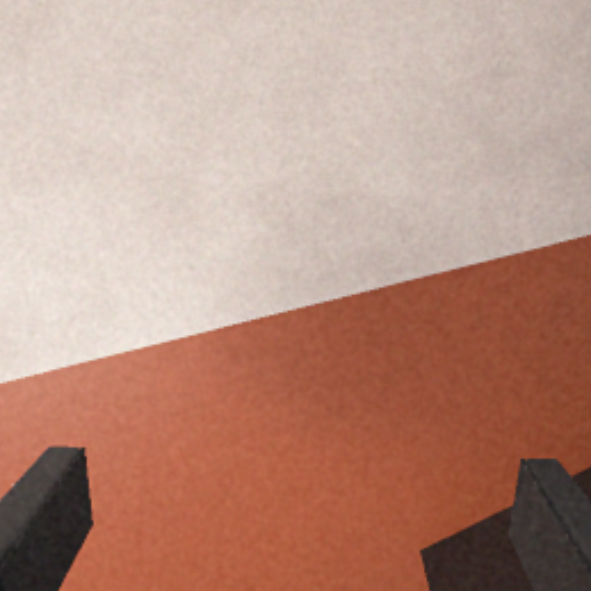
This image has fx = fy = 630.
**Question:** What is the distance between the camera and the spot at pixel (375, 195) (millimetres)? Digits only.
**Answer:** 171

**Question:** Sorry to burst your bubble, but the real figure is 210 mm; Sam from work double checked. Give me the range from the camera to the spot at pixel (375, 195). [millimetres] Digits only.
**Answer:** 210

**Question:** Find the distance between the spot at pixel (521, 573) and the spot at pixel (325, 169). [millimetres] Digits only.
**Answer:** 154

